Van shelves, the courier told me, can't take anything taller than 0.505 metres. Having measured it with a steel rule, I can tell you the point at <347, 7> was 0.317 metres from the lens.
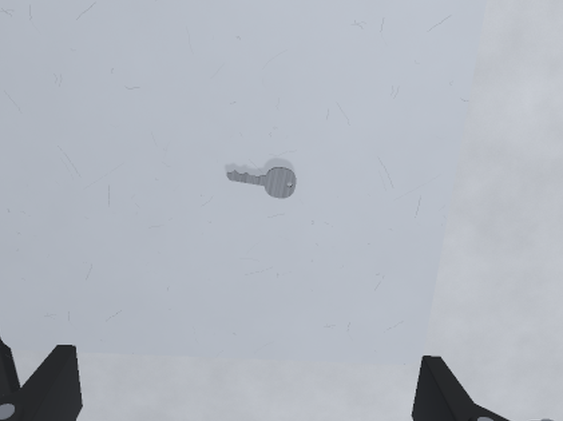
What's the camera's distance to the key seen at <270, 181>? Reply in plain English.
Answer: The depth is 0.352 metres.
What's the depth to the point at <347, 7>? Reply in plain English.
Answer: Depth: 0.317 metres.
